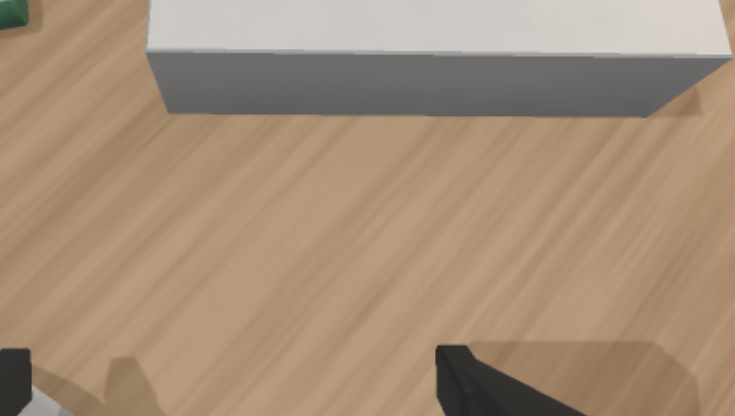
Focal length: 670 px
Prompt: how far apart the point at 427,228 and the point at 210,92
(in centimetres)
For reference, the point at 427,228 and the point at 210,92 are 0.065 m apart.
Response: 6.5

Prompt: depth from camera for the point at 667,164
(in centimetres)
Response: 19

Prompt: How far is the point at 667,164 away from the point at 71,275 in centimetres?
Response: 15.8

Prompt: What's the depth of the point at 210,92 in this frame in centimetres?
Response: 16.1

